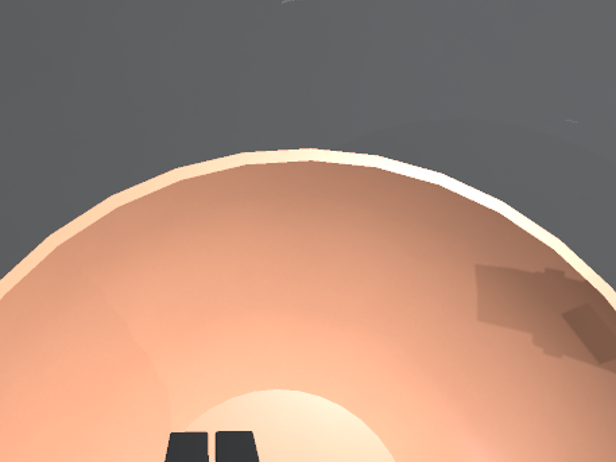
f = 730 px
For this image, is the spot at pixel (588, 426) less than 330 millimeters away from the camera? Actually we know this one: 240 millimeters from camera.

Yes

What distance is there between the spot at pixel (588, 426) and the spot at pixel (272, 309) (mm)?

106

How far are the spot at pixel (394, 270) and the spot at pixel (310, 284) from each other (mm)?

28

